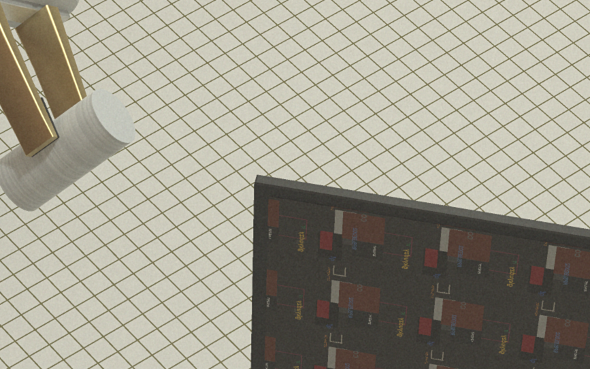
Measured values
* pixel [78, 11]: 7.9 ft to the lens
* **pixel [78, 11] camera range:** 7.9 ft
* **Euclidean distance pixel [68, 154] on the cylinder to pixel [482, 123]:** 2.1 ft
